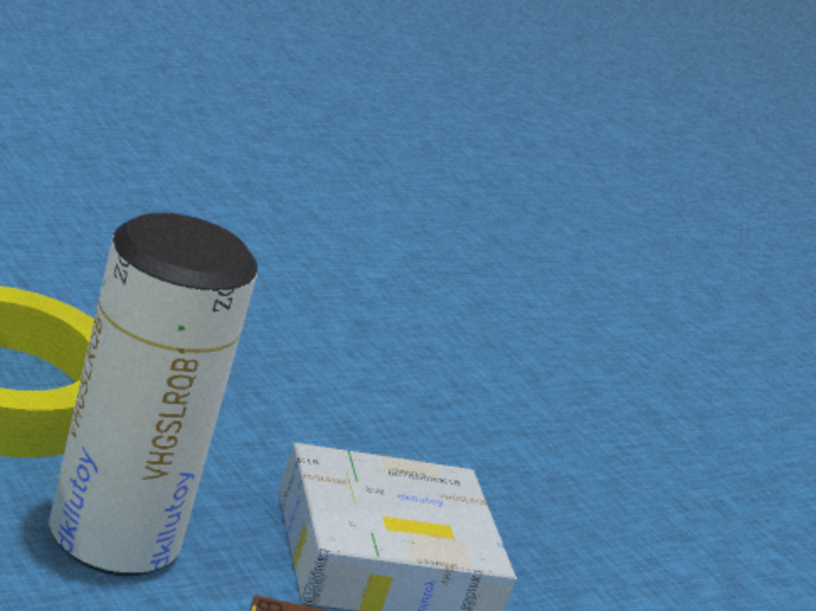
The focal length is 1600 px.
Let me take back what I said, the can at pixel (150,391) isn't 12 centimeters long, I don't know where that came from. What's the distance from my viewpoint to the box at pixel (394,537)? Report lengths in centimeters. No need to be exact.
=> 64 centimeters
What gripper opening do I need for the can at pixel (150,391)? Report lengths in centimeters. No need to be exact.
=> 5 centimeters
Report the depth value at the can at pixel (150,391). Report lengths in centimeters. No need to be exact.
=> 57 centimeters
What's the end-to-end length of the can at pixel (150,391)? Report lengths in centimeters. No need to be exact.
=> 14 centimeters
